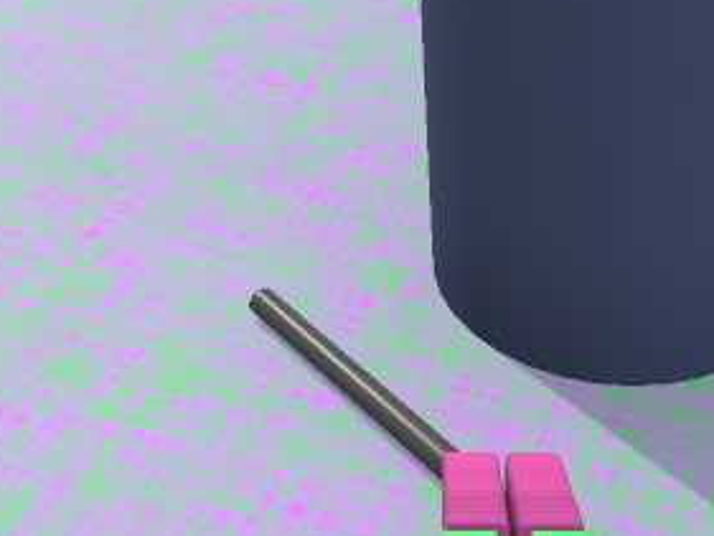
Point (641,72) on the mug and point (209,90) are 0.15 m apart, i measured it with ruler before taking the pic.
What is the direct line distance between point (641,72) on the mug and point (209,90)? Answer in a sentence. The answer is 0.15 m.
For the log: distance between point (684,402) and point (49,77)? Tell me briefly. Straight line: 0.187 m.
